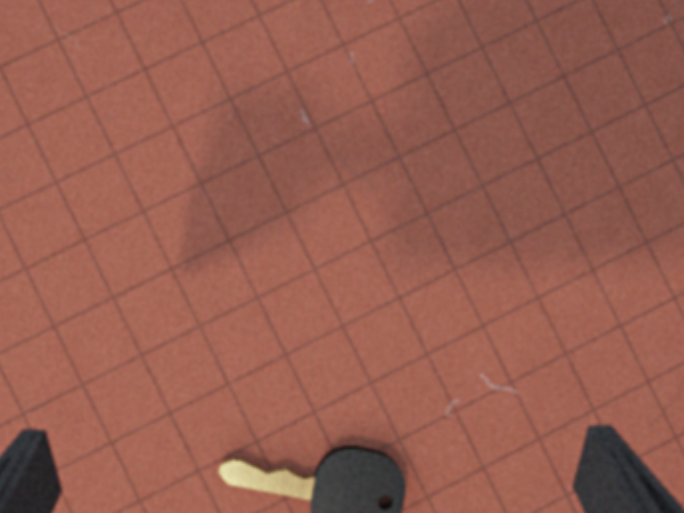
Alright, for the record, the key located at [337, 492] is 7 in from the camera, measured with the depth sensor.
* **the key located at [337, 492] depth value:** 7 in
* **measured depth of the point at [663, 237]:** 7 in
